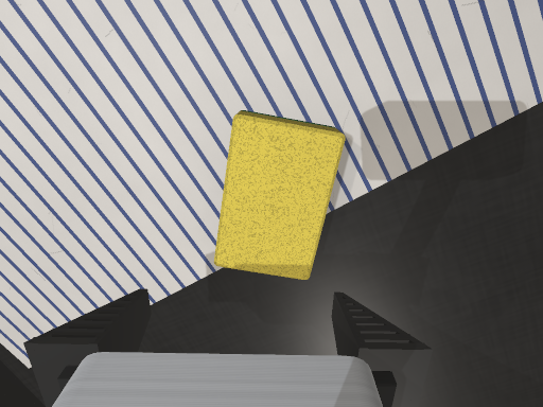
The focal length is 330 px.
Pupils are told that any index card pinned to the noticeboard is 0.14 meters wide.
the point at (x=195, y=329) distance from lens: 0.273 meters.
